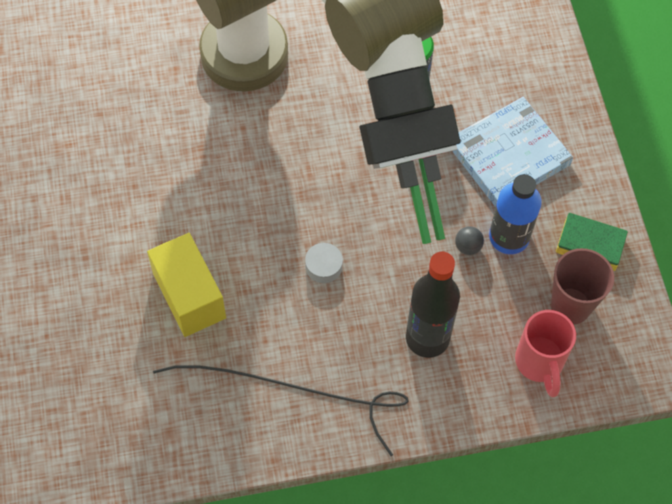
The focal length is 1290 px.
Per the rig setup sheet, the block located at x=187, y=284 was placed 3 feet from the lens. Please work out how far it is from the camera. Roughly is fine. 3 feet
